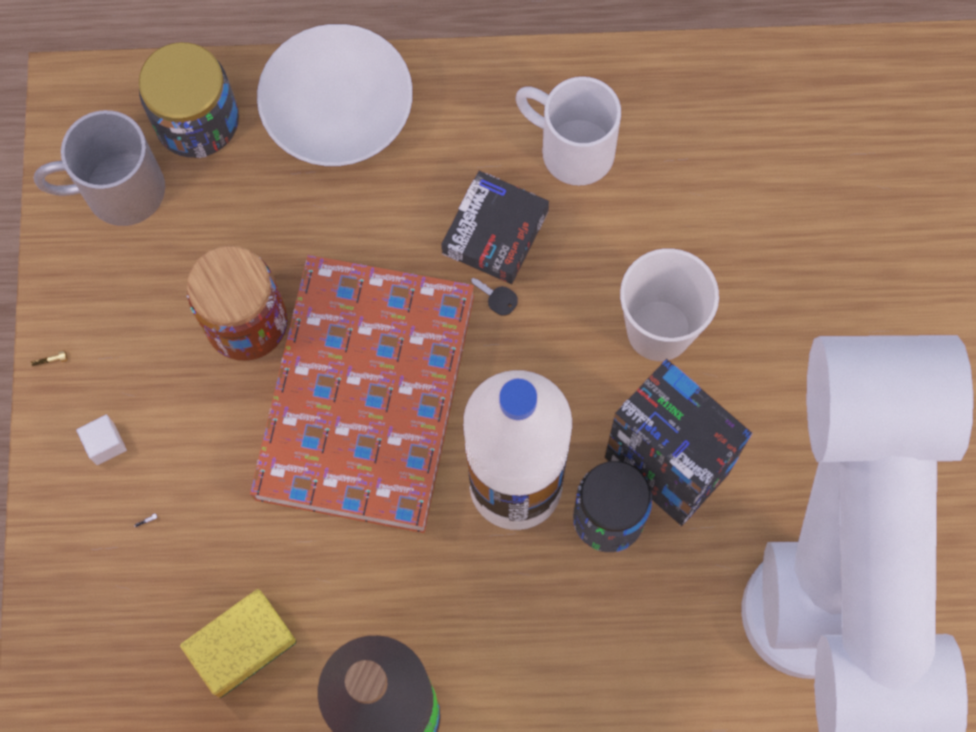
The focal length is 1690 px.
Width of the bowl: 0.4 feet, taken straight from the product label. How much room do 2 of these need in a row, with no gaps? 0.8 feet
